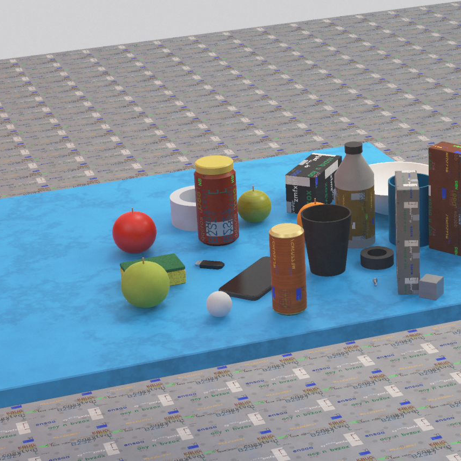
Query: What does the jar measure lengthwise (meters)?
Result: 0.16 m
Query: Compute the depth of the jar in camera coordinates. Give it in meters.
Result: 2.37 m
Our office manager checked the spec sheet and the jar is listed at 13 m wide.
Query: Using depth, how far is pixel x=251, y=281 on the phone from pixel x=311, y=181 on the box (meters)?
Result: 0.32 m
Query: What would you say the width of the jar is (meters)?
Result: That 13 m doesn't fit this picture. I'd estimate 0.07 m.
